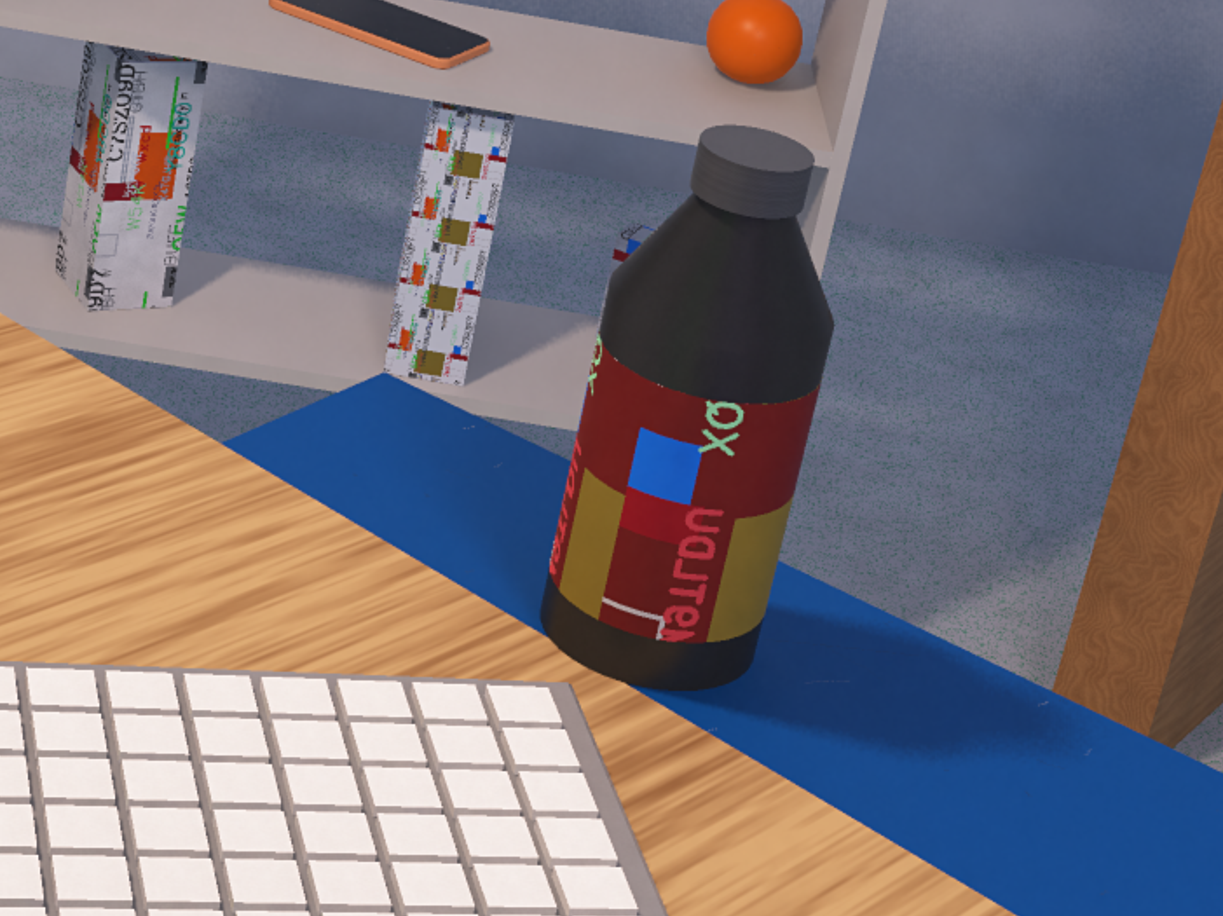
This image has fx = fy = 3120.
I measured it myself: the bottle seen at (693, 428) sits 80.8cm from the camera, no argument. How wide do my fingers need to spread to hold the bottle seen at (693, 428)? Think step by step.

Distance = 80.8 cm (as stated)
Edge pixels: (589, 381), (808, 433)
Size in pixels = √((808 - 589)² + (433 - 381)²) = 225 px
Actual size = distance × size in pixels / focal length = 80.8 × 225 / 3120 = 5.8 cm
